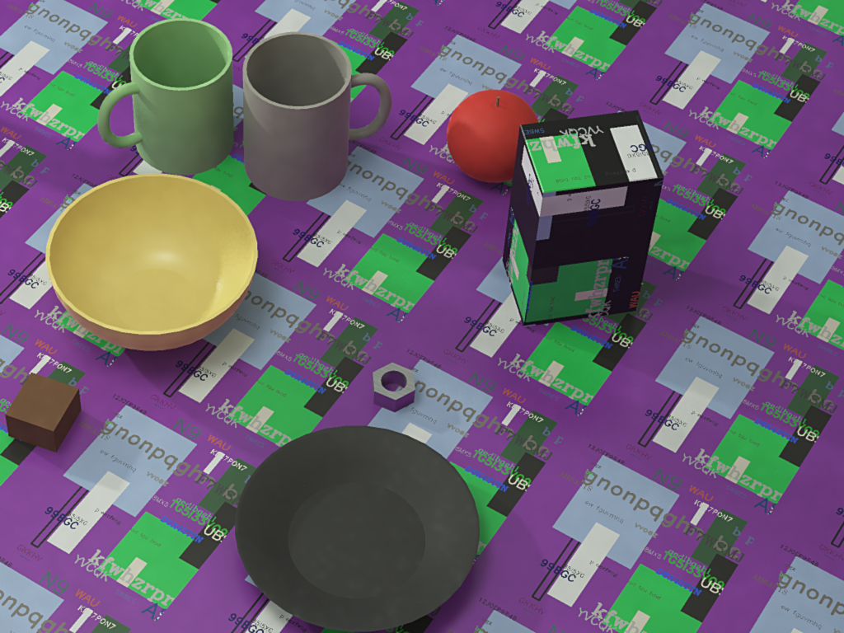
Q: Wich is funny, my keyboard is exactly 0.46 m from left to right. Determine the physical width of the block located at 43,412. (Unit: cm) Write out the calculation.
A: Depth ≈ 169.4 cm
Edge pixels: (13, 401), (73, 422)
Size in the image = √((73 - 13)² + (422 - 401)²) = 64 px
Focal length ≈ 2210 px
Actual size = depth · size in the image / focal length = 169.4 · 64 / 2210 = 4.9 cm
